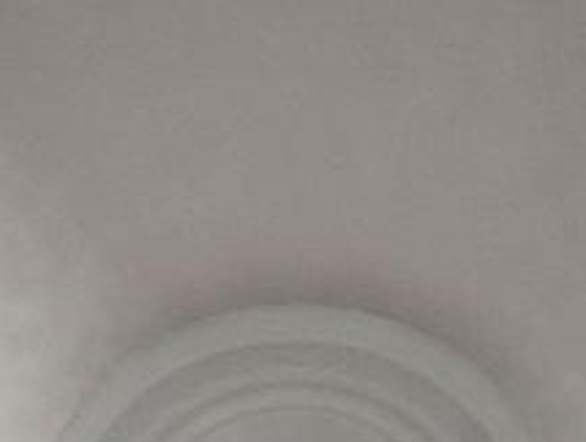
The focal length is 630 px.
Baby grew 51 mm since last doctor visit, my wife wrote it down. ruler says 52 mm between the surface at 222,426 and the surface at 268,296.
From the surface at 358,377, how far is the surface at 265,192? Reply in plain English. Straight line: 75 mm.
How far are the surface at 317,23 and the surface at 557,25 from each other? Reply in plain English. 83 mm
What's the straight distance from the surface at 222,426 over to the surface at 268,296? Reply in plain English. No need to estimate: it's 52 mm.
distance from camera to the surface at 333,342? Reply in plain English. It's 217 mm away.
